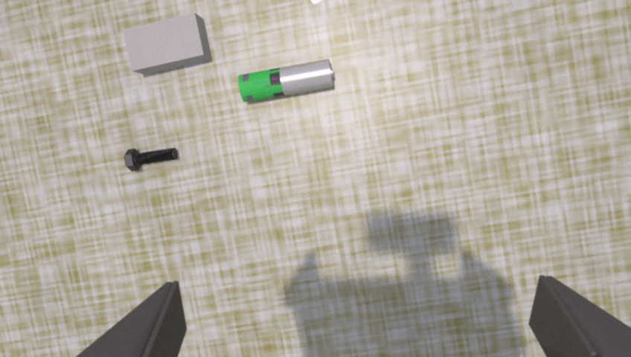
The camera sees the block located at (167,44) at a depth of 36.8 cm.
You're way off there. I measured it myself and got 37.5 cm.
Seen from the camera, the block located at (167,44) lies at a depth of 37.5 cm.
